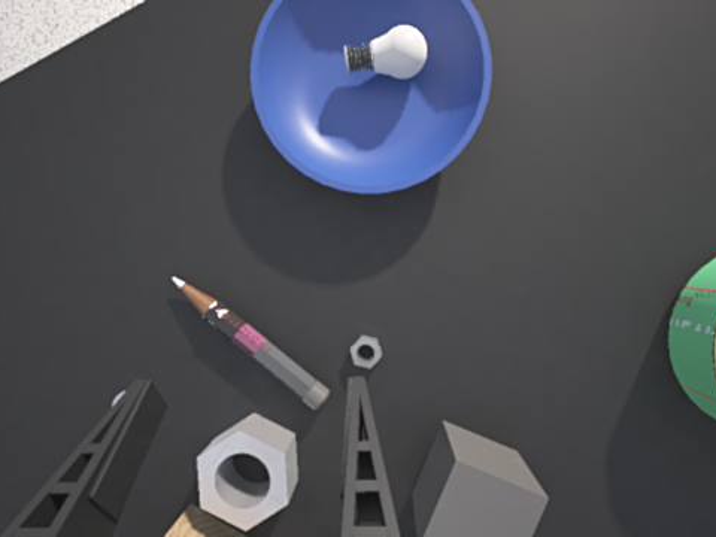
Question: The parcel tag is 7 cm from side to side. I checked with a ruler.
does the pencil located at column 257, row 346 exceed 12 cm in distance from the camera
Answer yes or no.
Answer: Yes

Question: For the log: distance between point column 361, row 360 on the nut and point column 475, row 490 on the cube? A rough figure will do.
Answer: About 7 cm

